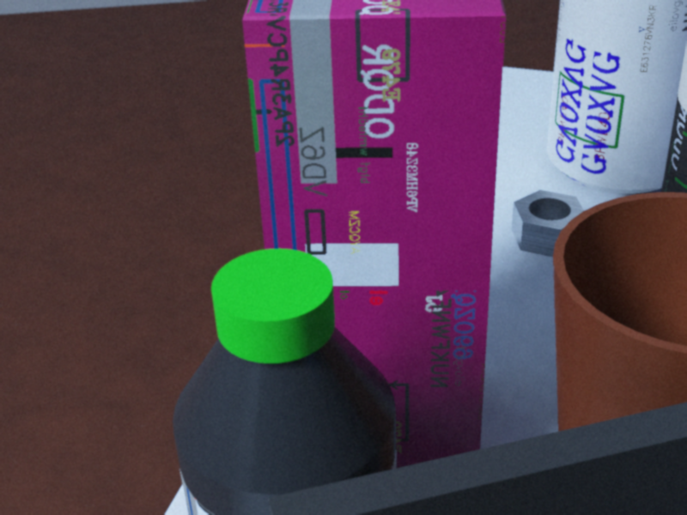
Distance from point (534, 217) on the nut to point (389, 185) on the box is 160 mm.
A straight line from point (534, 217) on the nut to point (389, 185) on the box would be 160 mm long.
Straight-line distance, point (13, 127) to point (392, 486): 1618 mm.
